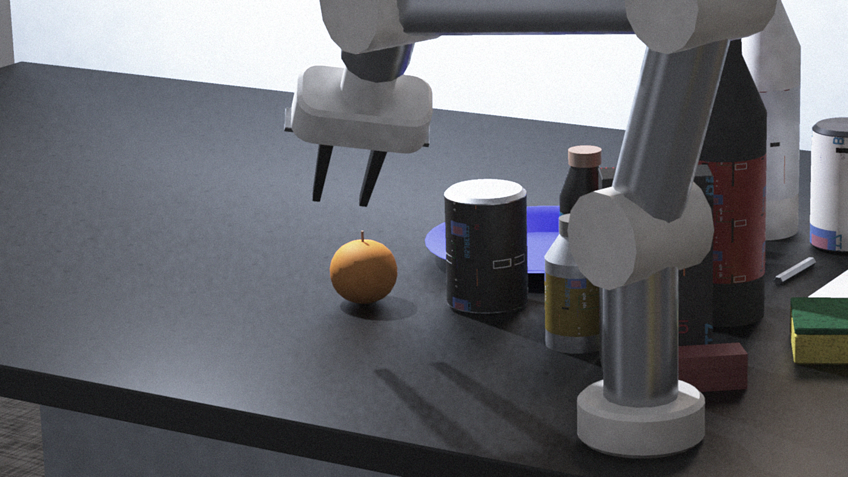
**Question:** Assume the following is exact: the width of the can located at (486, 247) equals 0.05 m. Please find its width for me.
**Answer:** According to the information above, 0.05 m.

